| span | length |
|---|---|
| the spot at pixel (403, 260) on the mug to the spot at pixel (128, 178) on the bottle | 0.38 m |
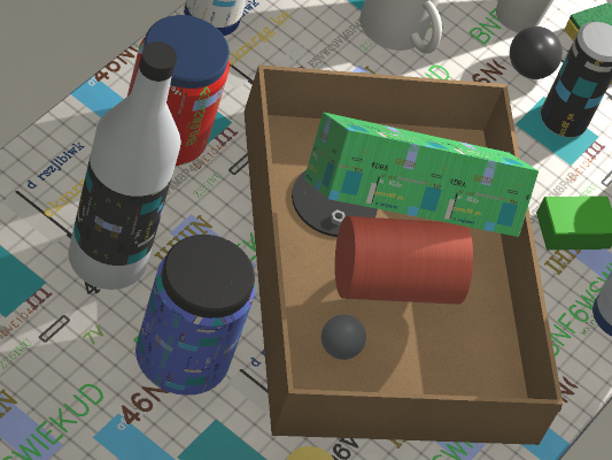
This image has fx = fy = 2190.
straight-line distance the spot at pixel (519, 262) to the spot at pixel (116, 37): 1.6 m
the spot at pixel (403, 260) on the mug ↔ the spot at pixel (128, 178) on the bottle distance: 0.38 m
